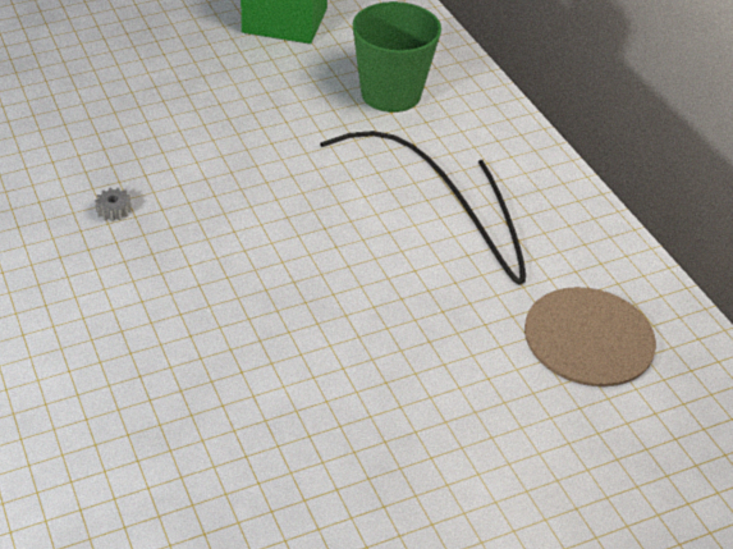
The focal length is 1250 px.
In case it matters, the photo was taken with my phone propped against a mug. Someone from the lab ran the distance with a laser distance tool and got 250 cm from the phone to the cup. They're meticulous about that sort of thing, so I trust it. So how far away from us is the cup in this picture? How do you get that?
Distance from the camera = 250.0 cm, as given
So the depth is 250.0 cm.
